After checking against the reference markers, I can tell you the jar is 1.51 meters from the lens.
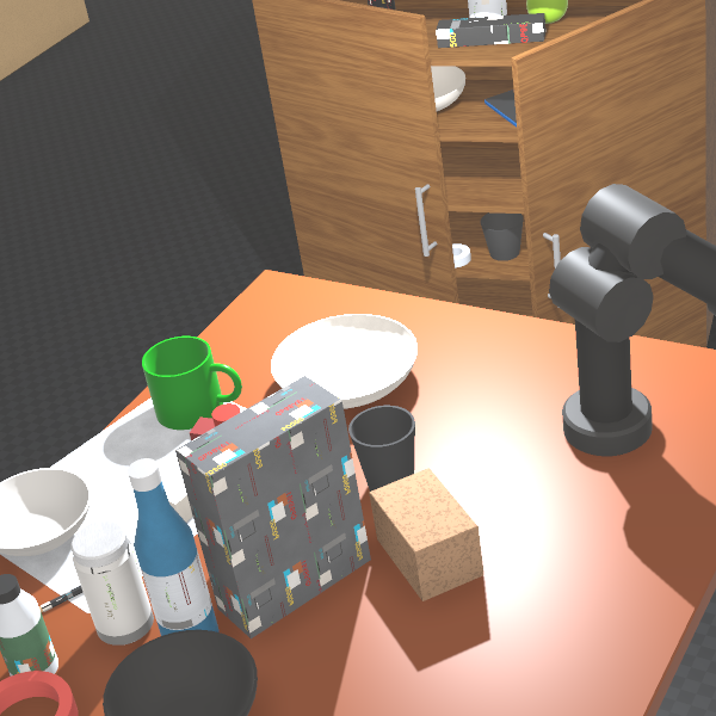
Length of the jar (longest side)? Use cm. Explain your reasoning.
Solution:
Distance from the camera = 151.0 cm (given)
Opposite edges: (92, 524), (132, 642)
Span in pixels = √((132 - 92)² + (642 - 524)²) = 125 px
Focal length ≈ 1450 px
Real span = distance from the camera × span in pixels / focal length = 151.0 × 125 / 1450 = 13.0 cm
